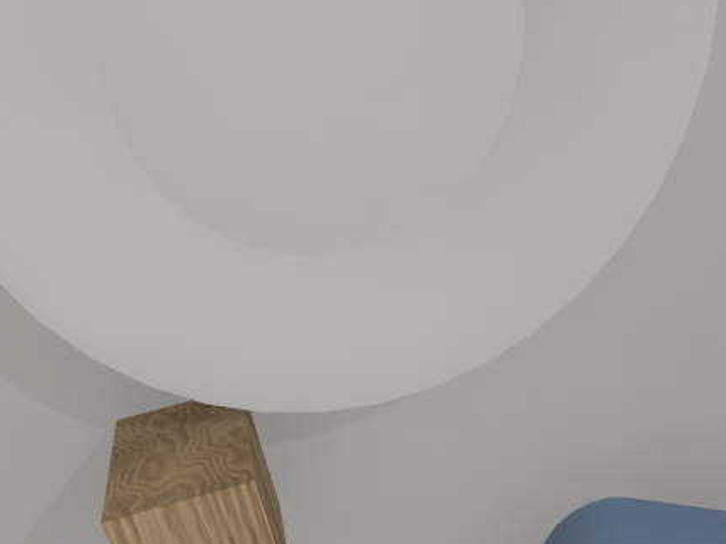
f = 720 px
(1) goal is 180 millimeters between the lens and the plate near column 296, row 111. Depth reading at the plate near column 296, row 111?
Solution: 161 millimeters
